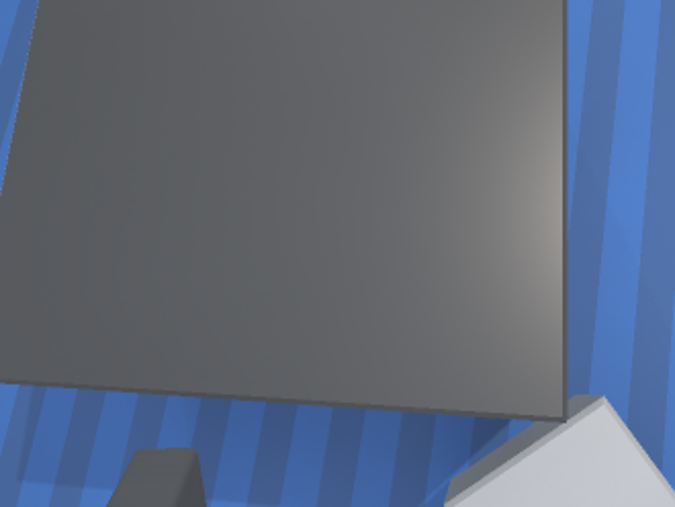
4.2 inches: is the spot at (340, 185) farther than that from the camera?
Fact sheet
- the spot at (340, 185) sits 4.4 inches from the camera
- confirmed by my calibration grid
yep
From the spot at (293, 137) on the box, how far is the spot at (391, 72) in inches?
0.8
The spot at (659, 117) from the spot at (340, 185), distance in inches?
5.1
